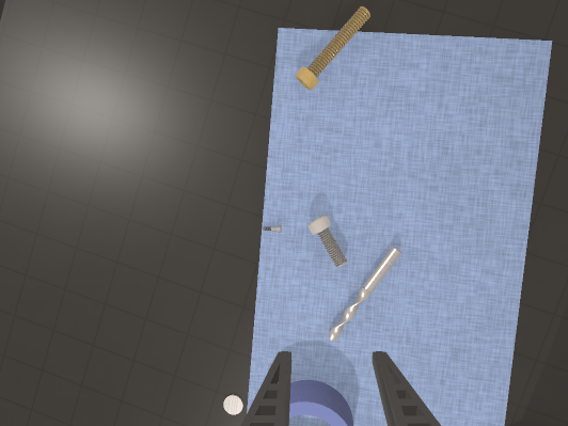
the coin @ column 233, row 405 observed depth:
18.3in.
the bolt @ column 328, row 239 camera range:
16.6in.
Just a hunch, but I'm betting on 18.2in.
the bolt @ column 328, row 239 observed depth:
16.6in.
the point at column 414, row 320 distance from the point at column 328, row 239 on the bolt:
5.5in.
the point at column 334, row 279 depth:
17.4in.
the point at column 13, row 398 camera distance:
20in.
